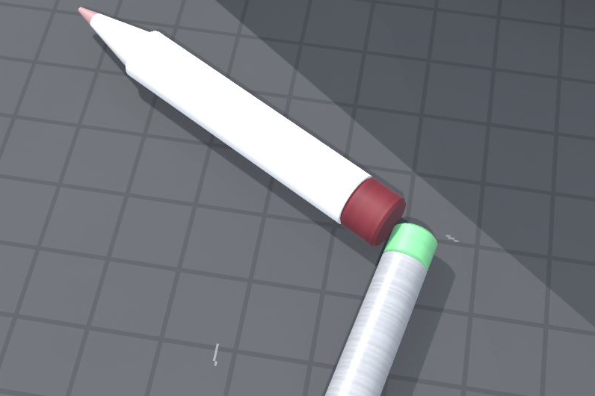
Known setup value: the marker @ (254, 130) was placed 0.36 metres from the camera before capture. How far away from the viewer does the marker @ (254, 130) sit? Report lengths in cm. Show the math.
Depth = 36.0 cm (given)
There's nothing to calculate: the depth is 36.0 cm.
